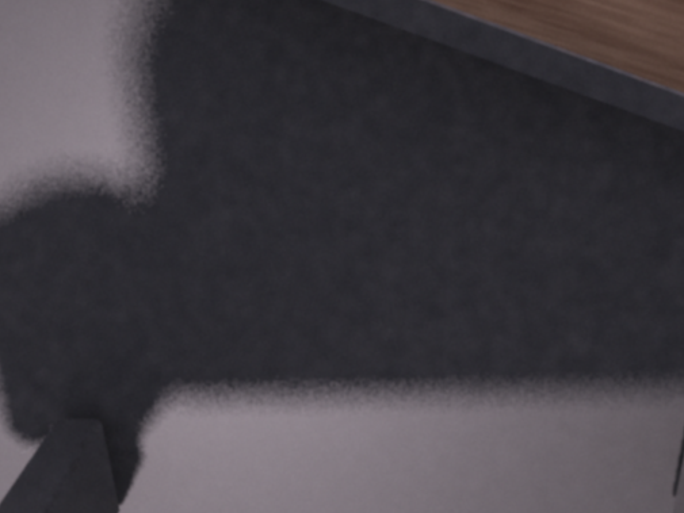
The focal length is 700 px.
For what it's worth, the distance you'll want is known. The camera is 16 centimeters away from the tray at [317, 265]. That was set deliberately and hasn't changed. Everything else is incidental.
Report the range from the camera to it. The answer is 16 centimeters.
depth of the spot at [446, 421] The camera is 17.6 centimeters from the spot at [446, 421].
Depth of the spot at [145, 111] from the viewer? The depth is 14.7 centimeters.
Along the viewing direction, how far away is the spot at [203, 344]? It's 17 centimeters away.
